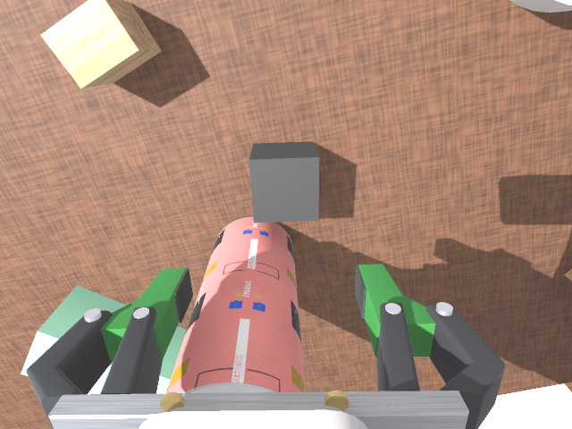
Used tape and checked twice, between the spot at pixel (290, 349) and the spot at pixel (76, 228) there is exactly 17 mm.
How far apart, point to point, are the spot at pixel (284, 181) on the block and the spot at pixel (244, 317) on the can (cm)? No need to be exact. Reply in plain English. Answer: About 7 cm.
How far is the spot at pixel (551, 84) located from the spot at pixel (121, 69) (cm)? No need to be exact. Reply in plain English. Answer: Around 23 cm.
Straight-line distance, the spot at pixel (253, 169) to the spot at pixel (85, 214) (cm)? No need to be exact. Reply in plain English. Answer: Approximately 12 cm.
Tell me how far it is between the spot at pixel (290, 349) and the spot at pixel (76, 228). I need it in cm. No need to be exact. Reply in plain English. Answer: I think there's been a mix-up: it looks like 17 cm, not 17 mm.
